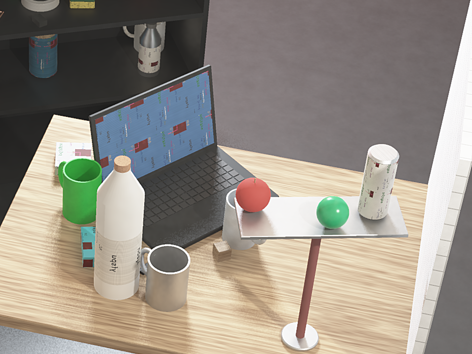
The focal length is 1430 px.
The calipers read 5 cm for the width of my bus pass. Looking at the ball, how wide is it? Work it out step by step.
Distance from the camera ~ 243.7 cm
Edge pixels: (318, 205), (347, 219)
Size in the image = sqrt((347 - 318)**2 + (219 - 205)**2) = 32 px
Real size = distance from the camera * size in the image / focal length = 243.7 * 32 / 1430 = 5.5 cm
